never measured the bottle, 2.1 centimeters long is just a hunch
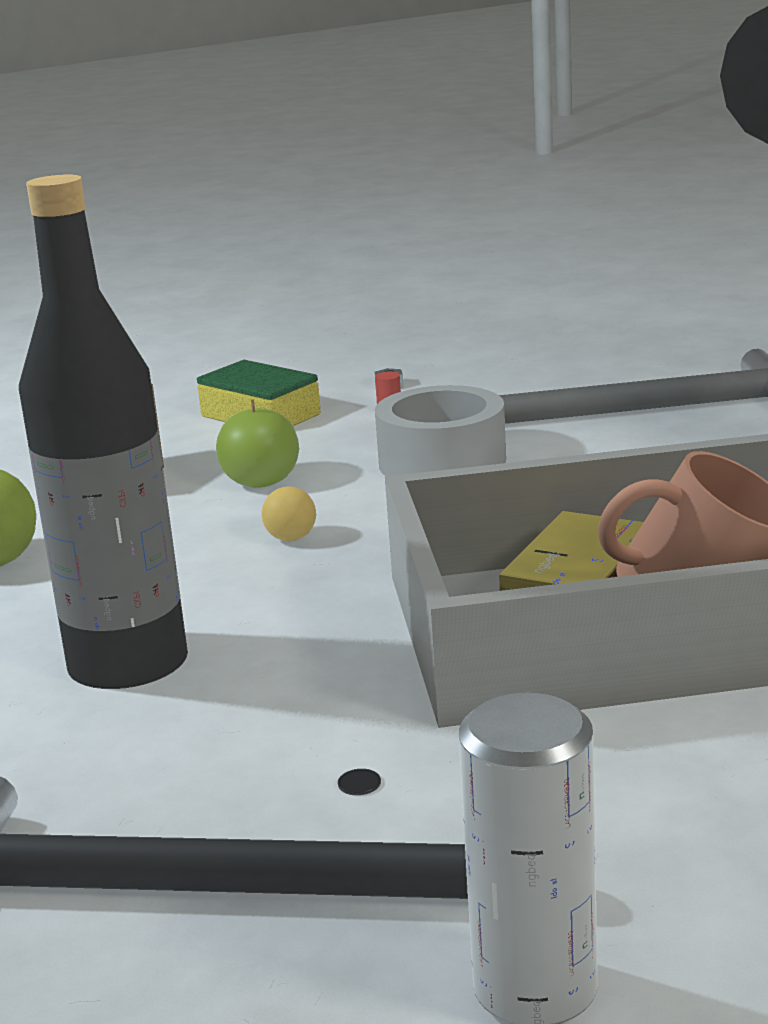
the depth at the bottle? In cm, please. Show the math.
Real size ≈ 30.5 cm
Edges: (49, 176), (136, 686)
Apparent size = √((136 − 49)² + (686 − 176)²) = 517 px
Focal length ≈ 1520 px
Depth = focal length × real size ÷ apparent size = 1520 × 30.5 ÷ 517 = 89.7 cm
